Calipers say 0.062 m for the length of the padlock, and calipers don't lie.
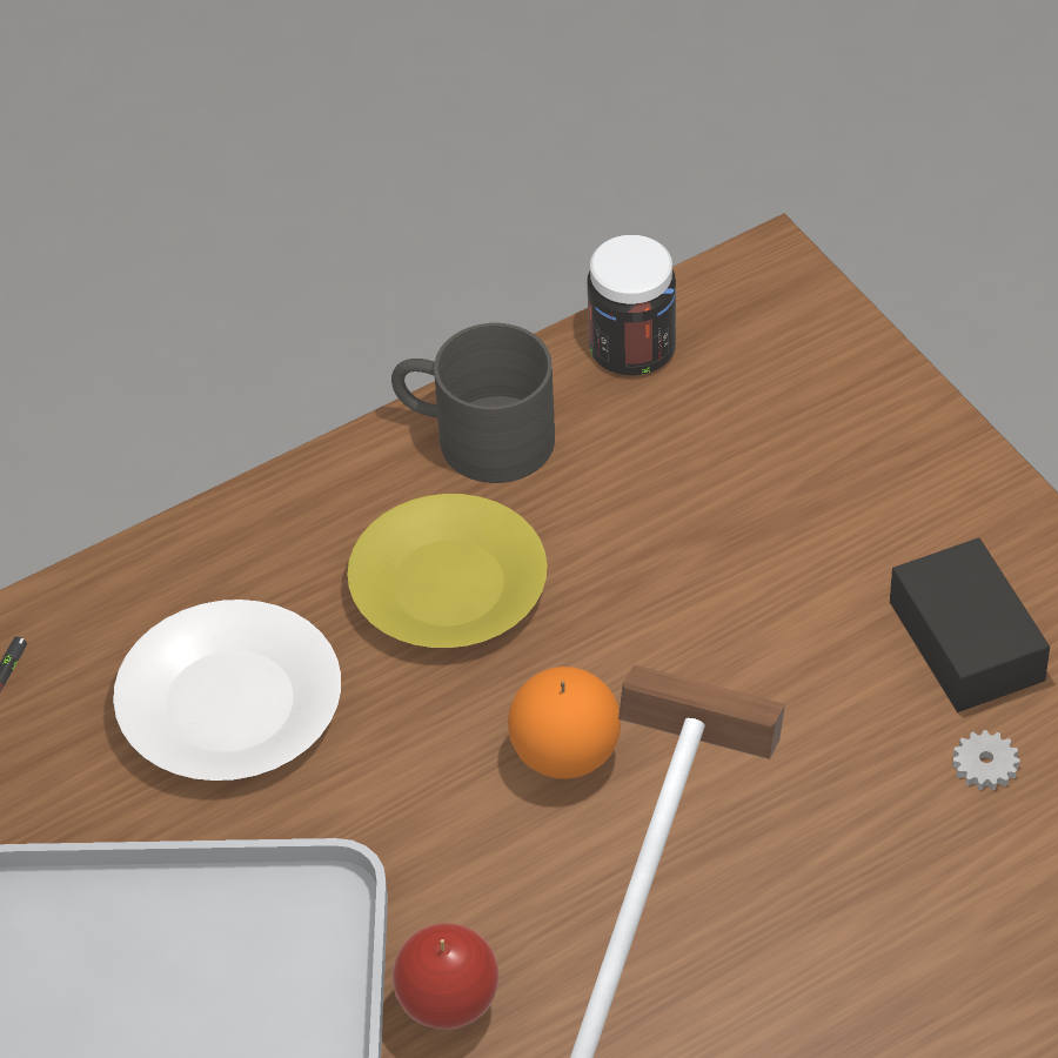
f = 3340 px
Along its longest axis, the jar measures 0.11 m.
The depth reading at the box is 2.35 m.
